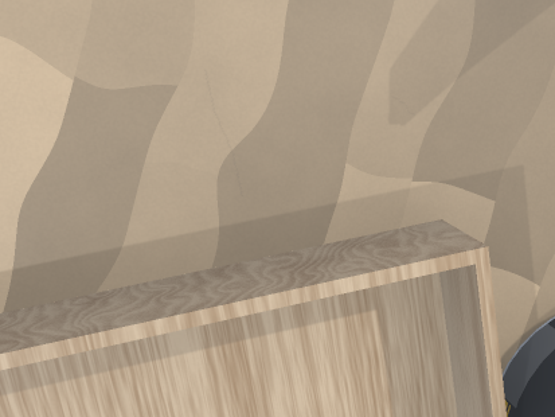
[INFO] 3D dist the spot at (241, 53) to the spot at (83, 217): 55 mm.
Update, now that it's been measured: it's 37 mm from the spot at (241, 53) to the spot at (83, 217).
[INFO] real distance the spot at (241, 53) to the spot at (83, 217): 37 mm.
